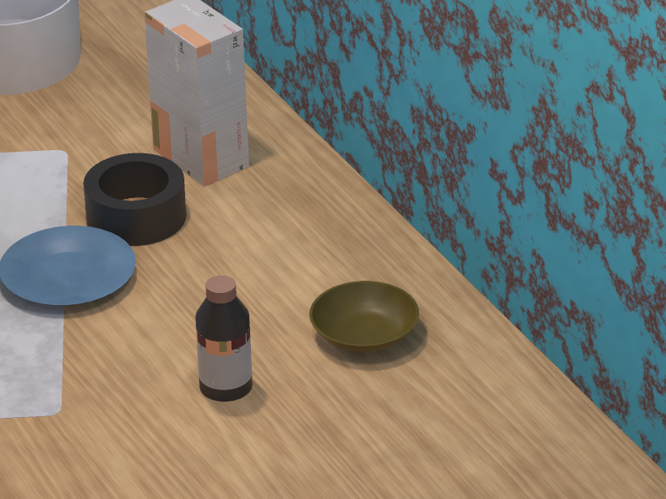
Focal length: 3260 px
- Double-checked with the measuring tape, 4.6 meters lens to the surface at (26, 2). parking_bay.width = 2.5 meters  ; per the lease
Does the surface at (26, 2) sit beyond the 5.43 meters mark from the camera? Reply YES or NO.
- NO
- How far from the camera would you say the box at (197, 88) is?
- 4.18 meters
